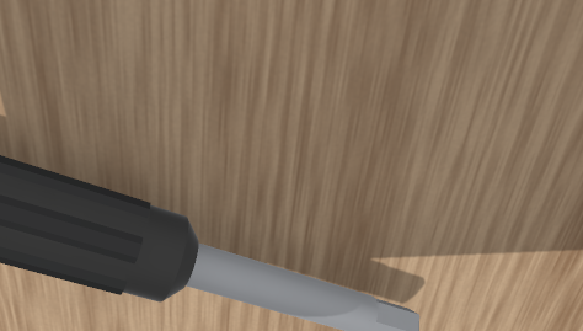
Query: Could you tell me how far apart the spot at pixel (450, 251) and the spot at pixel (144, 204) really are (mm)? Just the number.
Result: 61
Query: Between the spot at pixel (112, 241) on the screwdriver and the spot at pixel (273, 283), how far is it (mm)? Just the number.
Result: 30
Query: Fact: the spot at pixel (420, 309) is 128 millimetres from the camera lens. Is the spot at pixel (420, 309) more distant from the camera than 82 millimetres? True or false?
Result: True
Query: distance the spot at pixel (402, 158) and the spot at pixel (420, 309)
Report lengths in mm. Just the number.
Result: 39
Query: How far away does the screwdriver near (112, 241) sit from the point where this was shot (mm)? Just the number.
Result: 91
